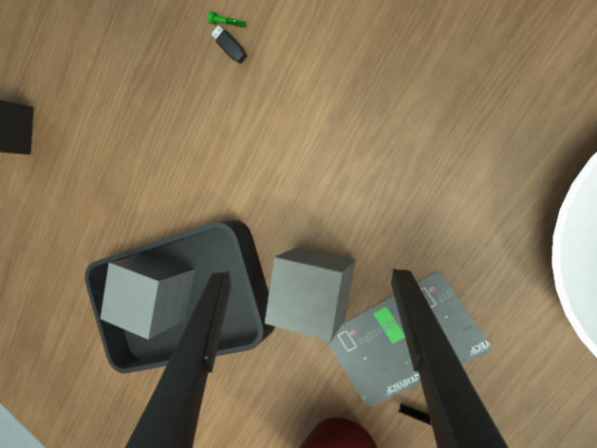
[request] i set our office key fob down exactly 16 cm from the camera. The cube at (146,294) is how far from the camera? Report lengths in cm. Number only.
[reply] 24.6
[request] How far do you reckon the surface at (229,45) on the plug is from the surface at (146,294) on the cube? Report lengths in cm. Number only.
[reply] 16.9
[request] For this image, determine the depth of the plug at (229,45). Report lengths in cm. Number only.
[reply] 25.2
